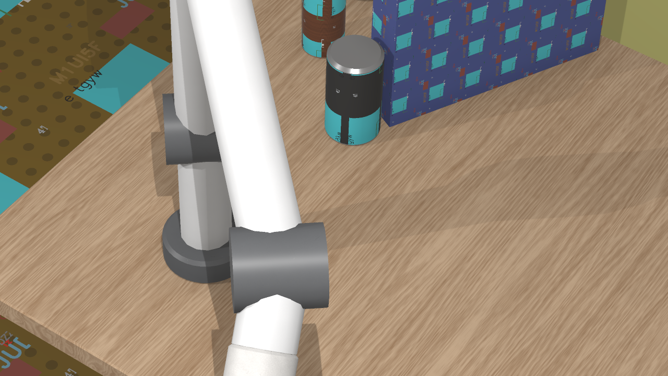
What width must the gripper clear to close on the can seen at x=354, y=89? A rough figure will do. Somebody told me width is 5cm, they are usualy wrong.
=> roughly 6cm
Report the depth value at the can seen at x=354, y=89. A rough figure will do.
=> Roughly 223cm from the viewpoint.
